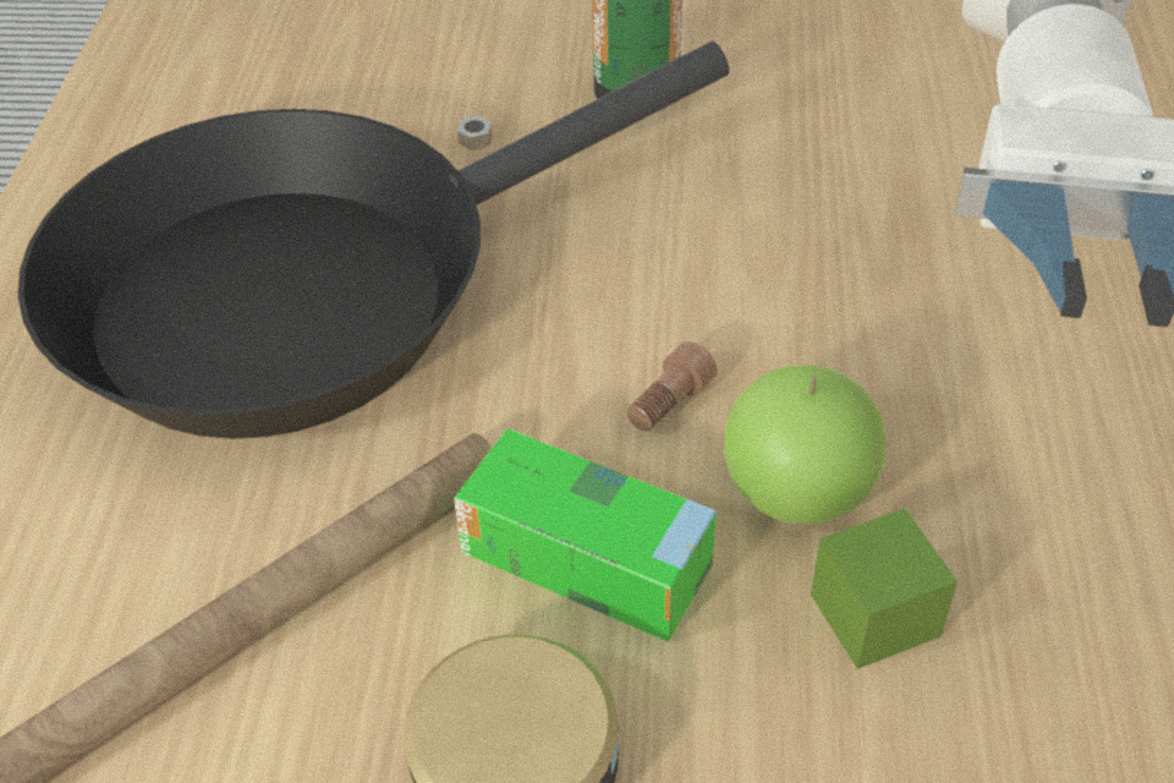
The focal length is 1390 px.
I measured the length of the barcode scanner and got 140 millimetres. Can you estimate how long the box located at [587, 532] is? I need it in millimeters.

approximately 113 millimetres

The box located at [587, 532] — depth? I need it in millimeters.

approximately 601 millimetres

